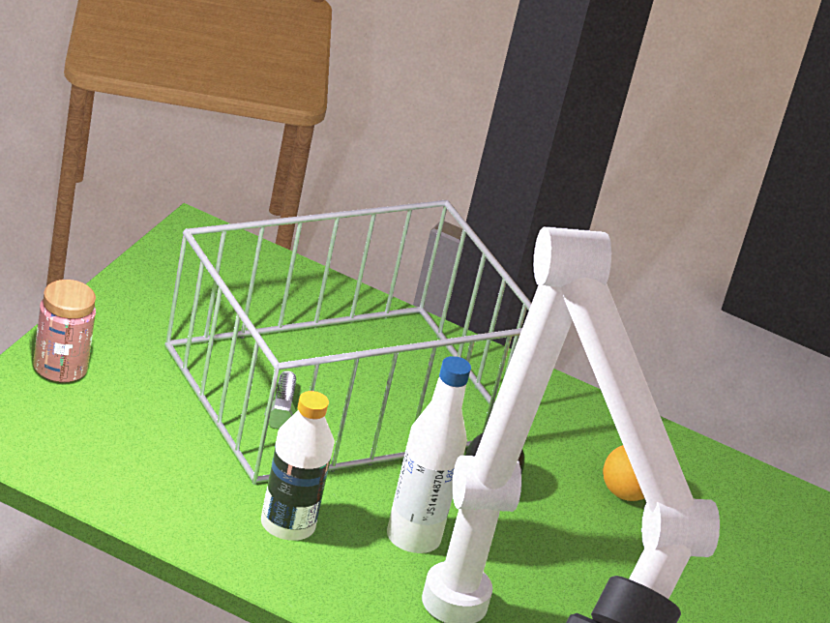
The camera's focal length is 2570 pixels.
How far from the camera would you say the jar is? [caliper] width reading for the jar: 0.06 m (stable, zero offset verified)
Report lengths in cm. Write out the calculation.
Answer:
Physical span ≈ 6.0 cm (given)
Endpoints: (38, 327), (92, 334)
Span in the image = √((92 − 38)² + (334 − 327)²) = 54 px
Depth = focal length × physical span / span in the image = 2570 × 6.0 / 54 = 285.6 cm
